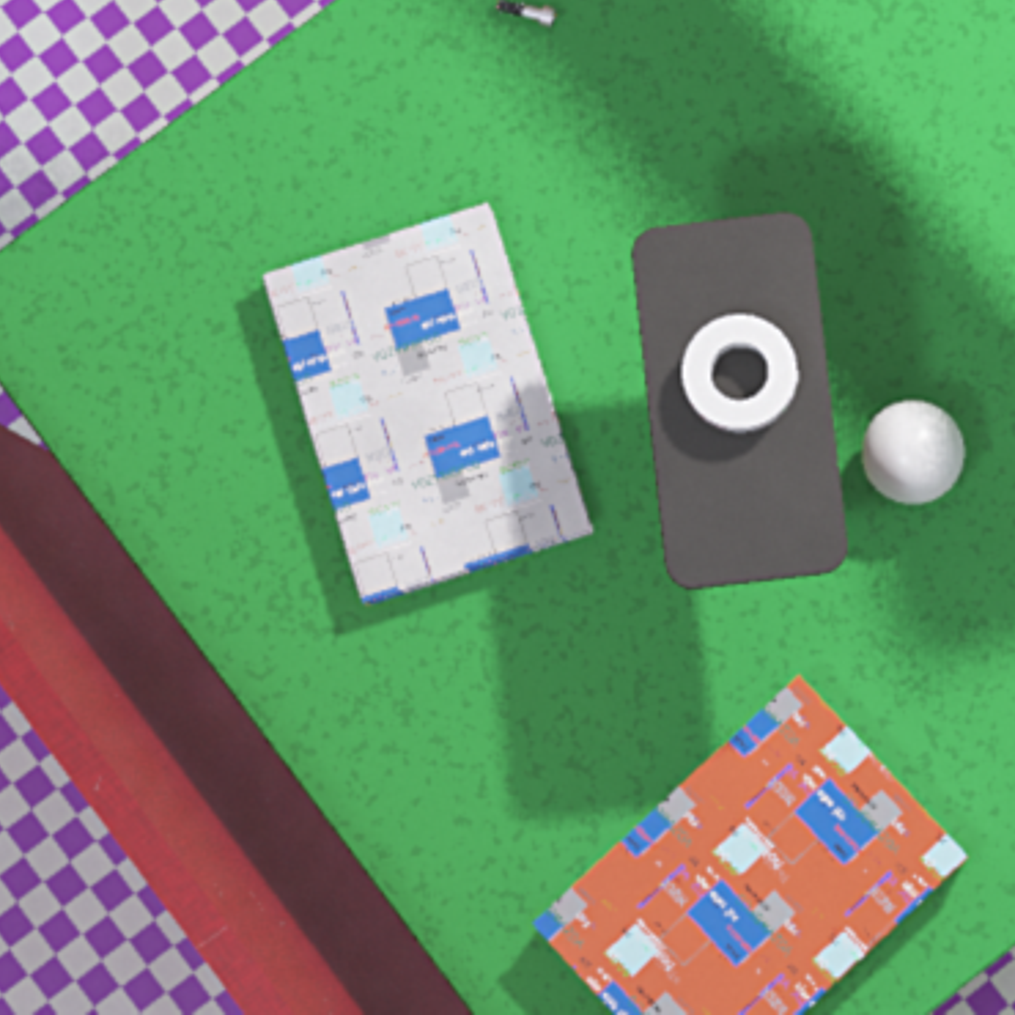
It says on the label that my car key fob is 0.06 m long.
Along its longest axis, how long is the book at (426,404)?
The span of the book at (426,404) along its longest direction is 0.2 m.

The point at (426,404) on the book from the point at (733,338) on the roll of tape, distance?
The Euclidean distance from the point at (426,404) on the book to the point at (733,338) on the roll of tape measures 0.22 m.

